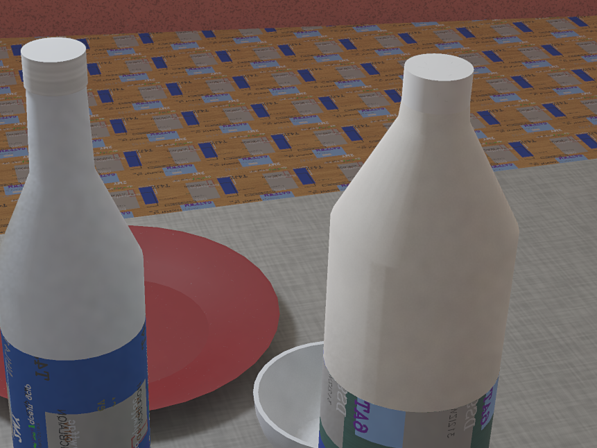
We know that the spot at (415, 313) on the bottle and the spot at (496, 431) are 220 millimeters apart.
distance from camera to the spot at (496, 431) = 630 millimeters.
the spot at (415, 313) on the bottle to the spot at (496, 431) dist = 220 millimeters.
